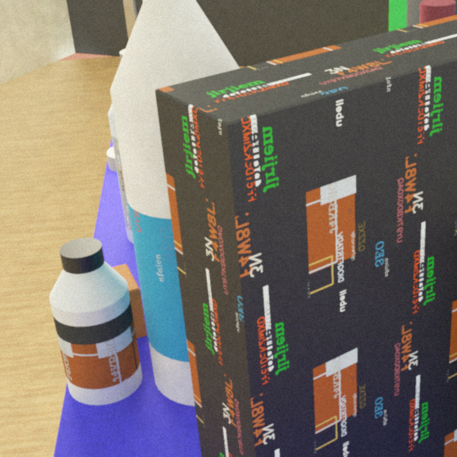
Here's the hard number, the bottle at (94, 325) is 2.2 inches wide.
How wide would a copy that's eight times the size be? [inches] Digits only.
17.6
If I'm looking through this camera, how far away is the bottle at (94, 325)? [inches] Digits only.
22.8
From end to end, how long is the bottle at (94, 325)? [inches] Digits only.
5.1
